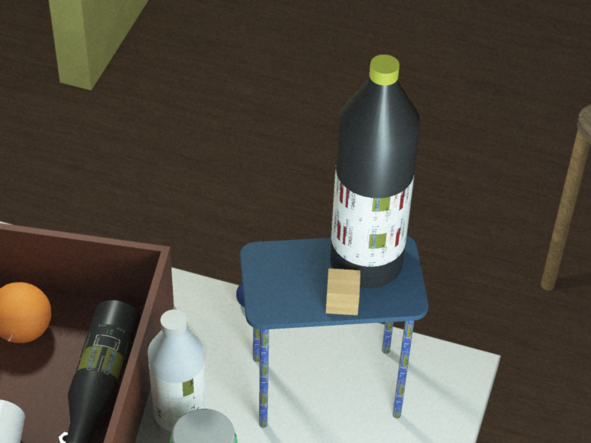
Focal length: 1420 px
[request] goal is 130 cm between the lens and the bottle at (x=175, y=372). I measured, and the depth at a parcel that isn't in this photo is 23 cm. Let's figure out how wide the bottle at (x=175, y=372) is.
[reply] About 6 cm across.
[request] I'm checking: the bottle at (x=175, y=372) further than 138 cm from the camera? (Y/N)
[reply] Y
